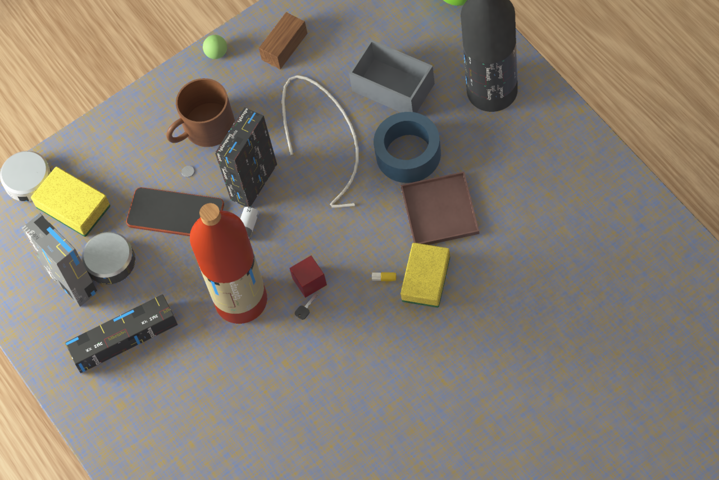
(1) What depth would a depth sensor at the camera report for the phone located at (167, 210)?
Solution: The z-distance from the camera to the phone located at (167, 210) is 3.1 m.
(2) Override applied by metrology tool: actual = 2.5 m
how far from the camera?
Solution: Seen from the camera, the phone located at (167, 210) lies at a depth of 2.5 m.
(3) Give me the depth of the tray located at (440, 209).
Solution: The tray located at (440, 209) has a depth from the camera of 2.47 m.
